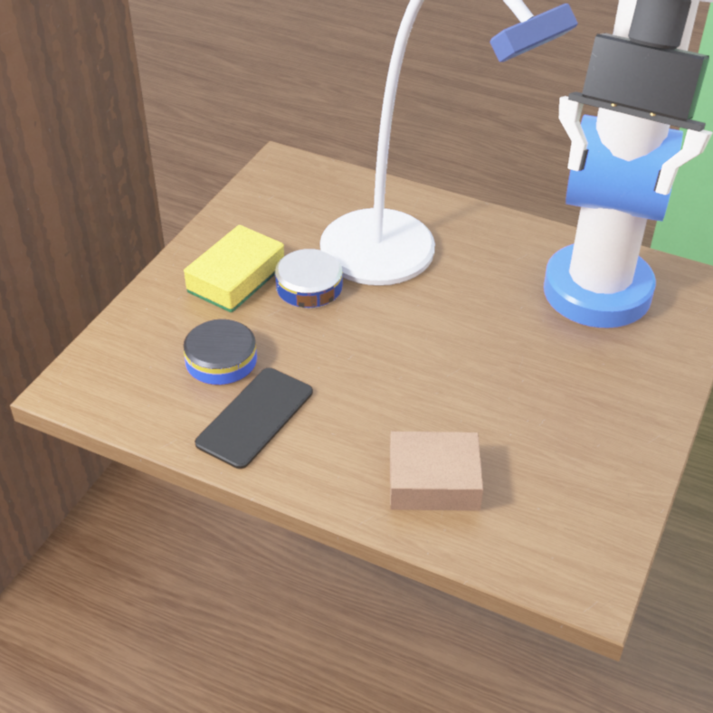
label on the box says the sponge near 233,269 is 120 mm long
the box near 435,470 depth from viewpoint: 1131 mm
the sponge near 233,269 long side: 120 mm
